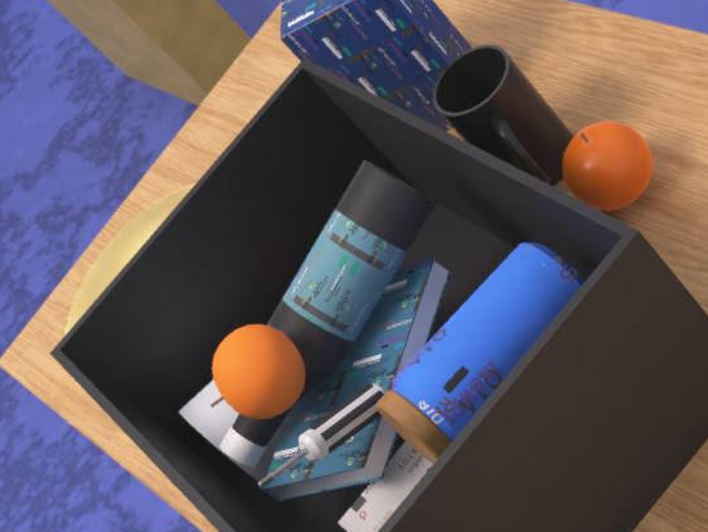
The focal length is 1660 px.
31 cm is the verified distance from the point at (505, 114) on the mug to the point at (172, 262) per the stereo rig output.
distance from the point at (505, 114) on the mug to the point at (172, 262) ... 31 cm
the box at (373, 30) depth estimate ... 147 cm
